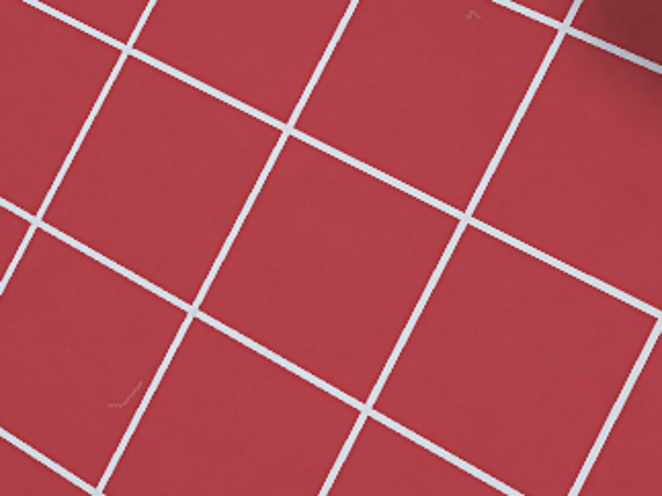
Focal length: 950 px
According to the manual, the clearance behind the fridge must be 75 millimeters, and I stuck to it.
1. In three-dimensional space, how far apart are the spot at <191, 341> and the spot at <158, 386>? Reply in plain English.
My estimate is 13 millimeters.
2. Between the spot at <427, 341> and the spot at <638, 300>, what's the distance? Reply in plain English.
My estimate is 46 millimeters.
